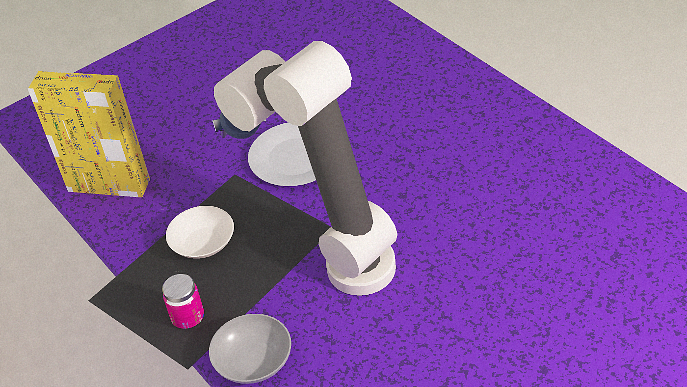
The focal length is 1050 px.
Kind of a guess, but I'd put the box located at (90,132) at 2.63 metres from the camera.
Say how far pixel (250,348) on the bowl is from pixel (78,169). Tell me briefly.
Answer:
A string stretched from pixel (250,348) on the bowl to pixel (78,169) would measure 0.59 metres.
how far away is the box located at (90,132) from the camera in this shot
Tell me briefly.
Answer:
The depth of the box located at (90,132) is 2.15 metres.
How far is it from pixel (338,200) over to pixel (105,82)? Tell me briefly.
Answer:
A string stretched from pixel (338,200) to pixel (105,82) would measure 0.55 metres.
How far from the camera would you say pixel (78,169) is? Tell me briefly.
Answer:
The distance from the camera to pixel (78,169) is 2.24 metres.
